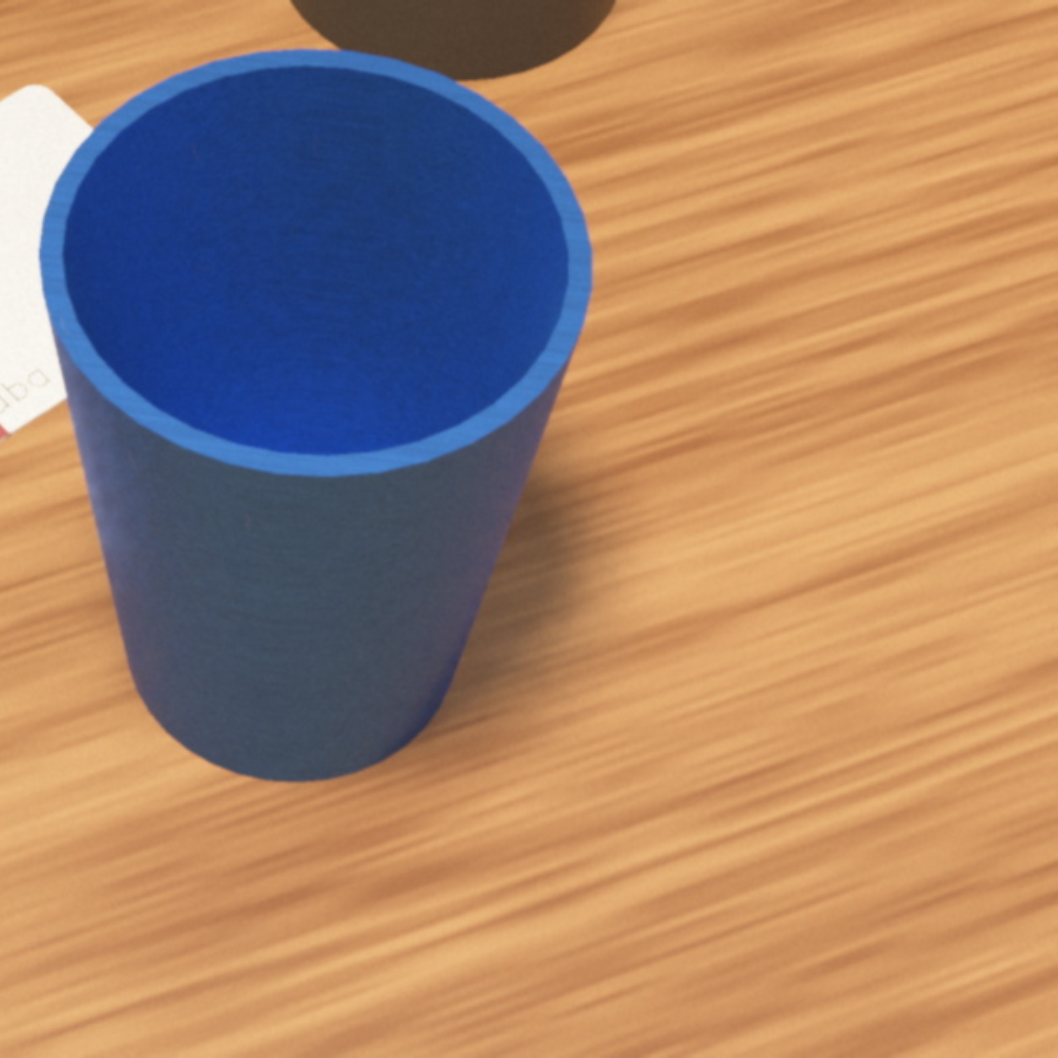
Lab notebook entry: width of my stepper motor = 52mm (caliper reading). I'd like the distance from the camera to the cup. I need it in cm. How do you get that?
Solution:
Real size ≈ 6.5 cm
Edge pixels: (81, 464), (574, 350)
Size in the image = sqrt((574 - 81)^2 + (464 - 350)^2) = 506 px
Focal length ≈ 3300 px
Distance from the camera = focal length * real size / size in the image = 3300 * 6.5 / 506 = 42.4 cm
